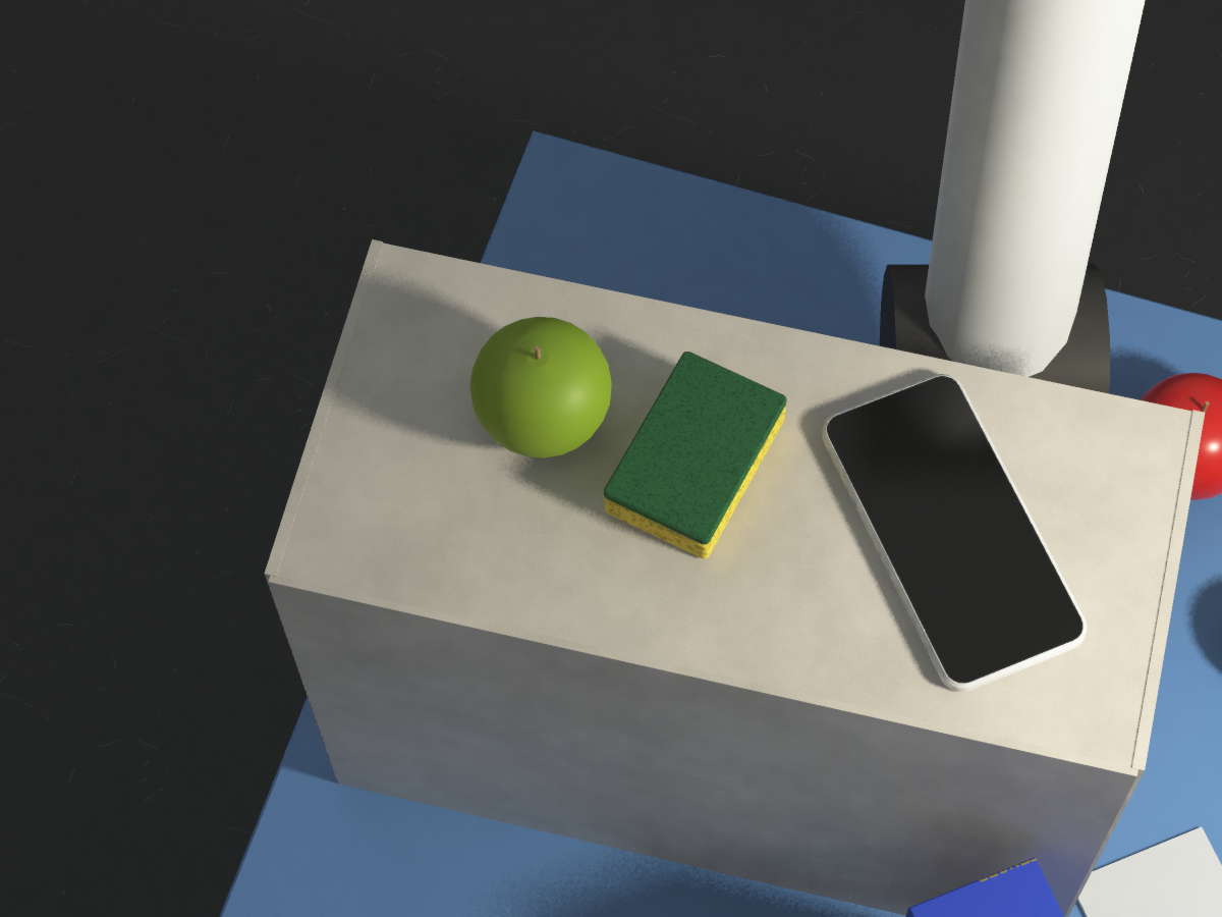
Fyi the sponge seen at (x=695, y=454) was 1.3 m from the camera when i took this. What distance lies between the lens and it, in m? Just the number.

1.3

